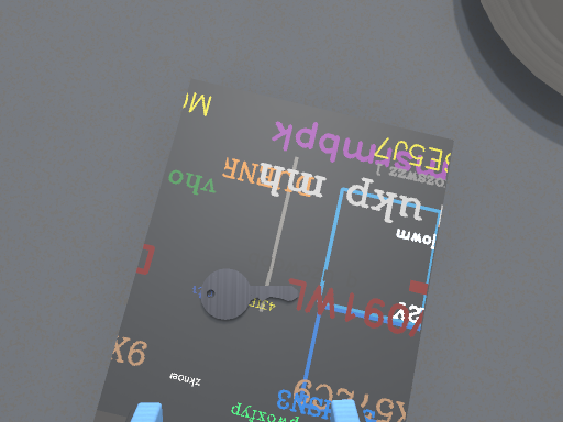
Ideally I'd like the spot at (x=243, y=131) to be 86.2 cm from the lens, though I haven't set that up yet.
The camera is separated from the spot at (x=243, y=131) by 23.6 cm.
